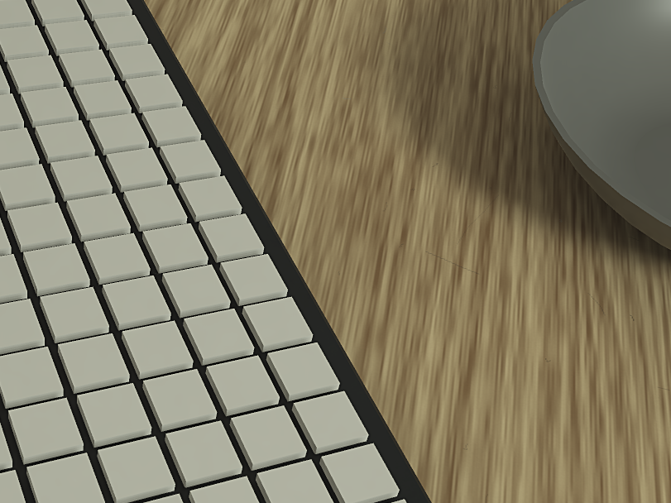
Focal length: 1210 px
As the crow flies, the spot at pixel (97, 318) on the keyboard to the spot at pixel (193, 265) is 0.04 m.
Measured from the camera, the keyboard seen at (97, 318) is 0.35 m away.
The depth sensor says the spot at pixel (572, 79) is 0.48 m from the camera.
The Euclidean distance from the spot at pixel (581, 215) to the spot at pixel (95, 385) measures 0.2 m.
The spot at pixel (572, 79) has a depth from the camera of 0.48 m.
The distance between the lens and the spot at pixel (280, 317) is 0.36 m.
